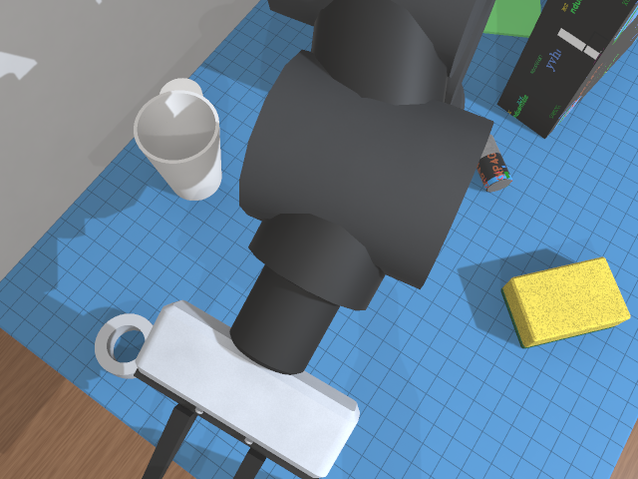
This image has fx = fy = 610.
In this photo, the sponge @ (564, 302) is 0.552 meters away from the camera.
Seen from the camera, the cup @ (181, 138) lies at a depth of 0.613 meters.
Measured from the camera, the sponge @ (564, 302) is 0.552 meters away.
